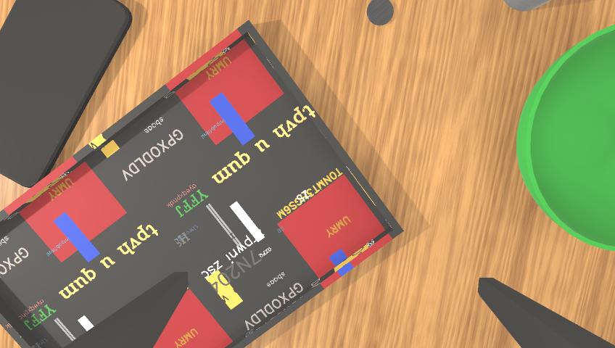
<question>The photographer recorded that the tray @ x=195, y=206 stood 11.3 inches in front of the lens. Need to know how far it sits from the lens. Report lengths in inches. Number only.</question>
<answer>11.3</answer>
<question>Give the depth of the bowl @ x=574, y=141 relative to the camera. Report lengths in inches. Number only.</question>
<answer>11.4</answer>
